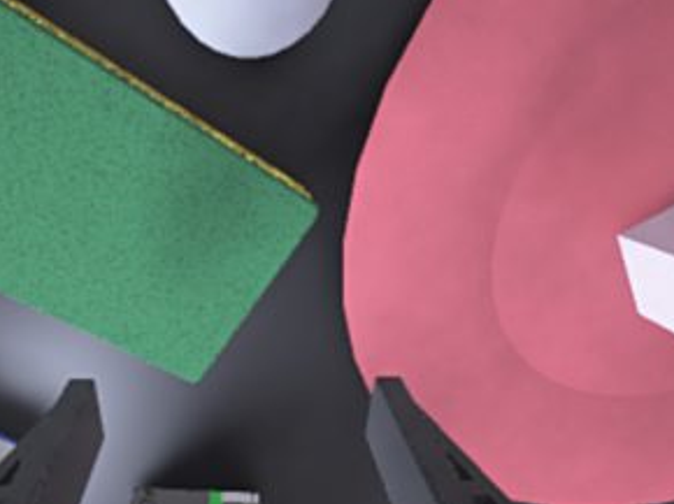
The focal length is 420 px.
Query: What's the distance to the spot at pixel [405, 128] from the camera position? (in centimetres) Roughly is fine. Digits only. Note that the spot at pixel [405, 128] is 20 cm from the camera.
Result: 20
